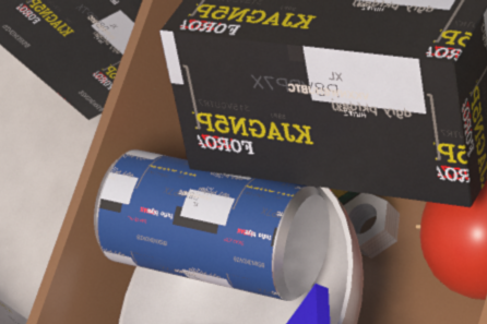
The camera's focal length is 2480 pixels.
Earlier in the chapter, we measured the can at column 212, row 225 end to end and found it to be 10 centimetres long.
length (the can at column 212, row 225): 10 centimetres
